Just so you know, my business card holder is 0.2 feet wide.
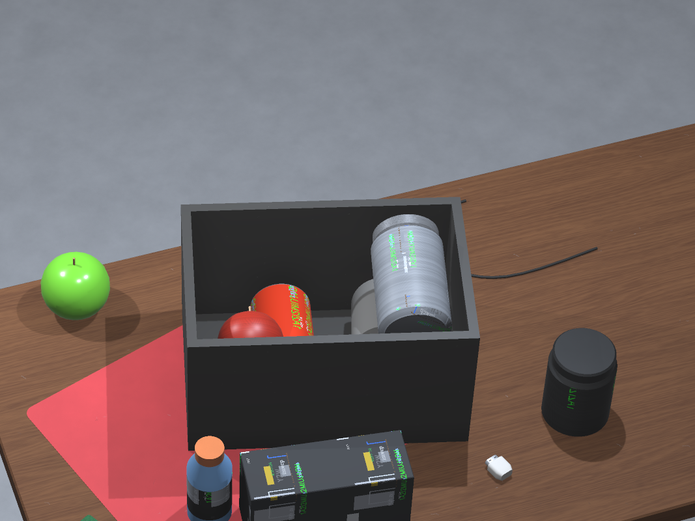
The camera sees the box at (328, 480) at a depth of 8.9 feet.
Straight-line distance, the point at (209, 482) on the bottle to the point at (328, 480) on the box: 0.4 feet.
